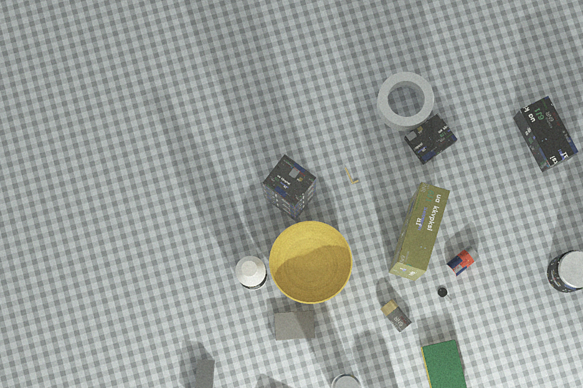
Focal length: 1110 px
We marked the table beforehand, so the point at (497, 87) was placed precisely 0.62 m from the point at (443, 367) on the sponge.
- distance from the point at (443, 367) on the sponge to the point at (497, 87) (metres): 0.62
